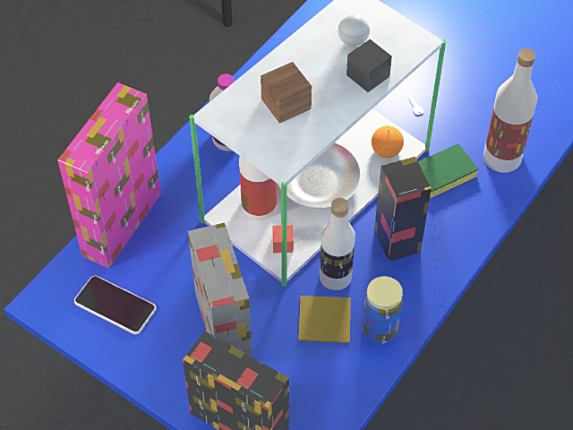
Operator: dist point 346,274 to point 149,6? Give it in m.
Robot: 1.65 m
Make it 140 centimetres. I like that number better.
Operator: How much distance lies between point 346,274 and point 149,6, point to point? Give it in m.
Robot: 1.65 m
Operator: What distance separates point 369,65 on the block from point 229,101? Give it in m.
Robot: 0.25 m
